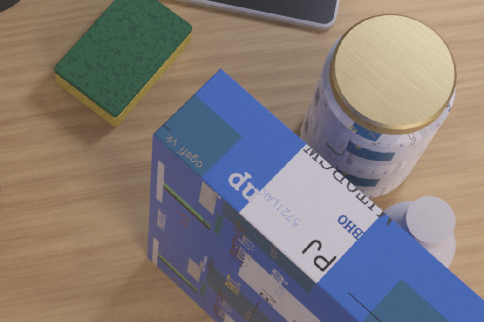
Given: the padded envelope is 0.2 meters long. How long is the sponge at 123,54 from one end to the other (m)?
0.098 meters
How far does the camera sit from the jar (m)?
0.834 meters
